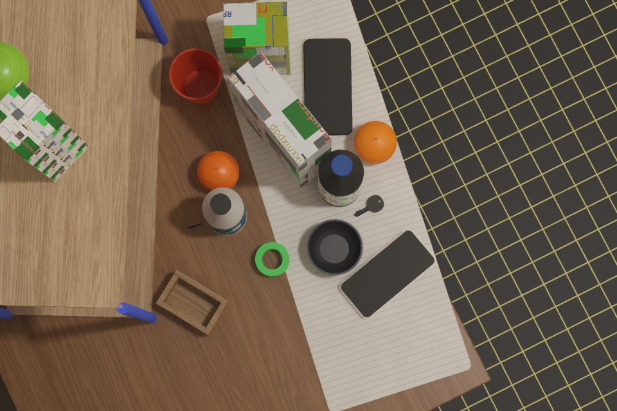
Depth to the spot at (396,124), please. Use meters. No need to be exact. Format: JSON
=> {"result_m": 2.7}
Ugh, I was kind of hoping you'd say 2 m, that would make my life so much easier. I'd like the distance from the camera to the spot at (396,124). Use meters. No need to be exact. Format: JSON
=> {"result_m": 2.7}
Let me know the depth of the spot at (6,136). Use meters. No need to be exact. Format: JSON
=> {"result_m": 1.6}
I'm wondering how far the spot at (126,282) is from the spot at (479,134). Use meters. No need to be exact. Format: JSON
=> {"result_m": 0.9}
